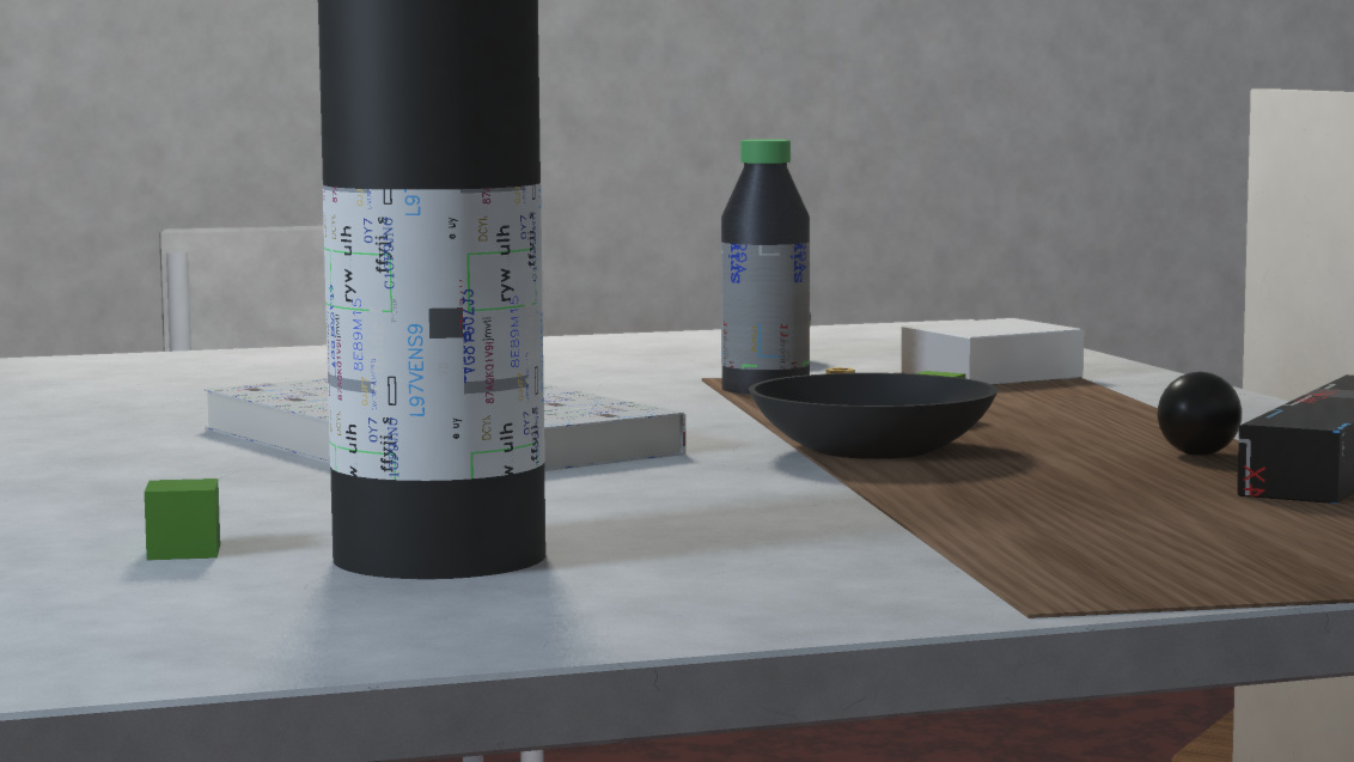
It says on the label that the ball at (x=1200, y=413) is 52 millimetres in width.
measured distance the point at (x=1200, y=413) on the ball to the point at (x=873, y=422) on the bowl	207 millimetres.
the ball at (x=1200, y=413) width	52 millimetres.
